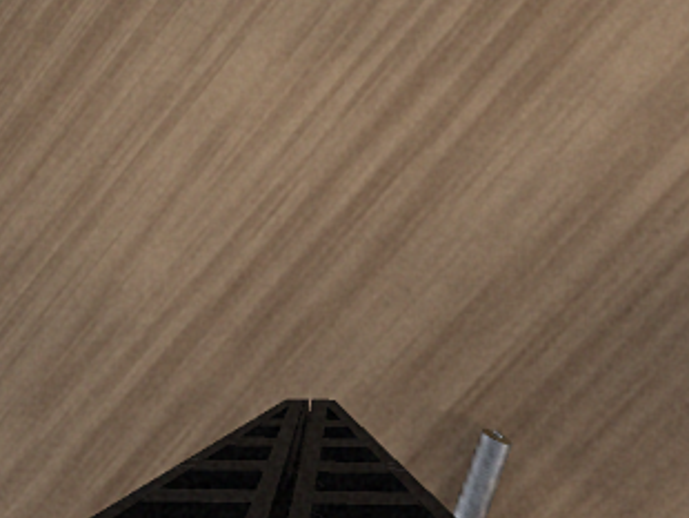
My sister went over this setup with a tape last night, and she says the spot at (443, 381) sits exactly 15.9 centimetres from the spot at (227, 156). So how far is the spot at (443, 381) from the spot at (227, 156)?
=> 15.9 centimetres
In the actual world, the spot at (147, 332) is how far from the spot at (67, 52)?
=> 18.4 centimetres
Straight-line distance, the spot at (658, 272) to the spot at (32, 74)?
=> 36.7 centimetres
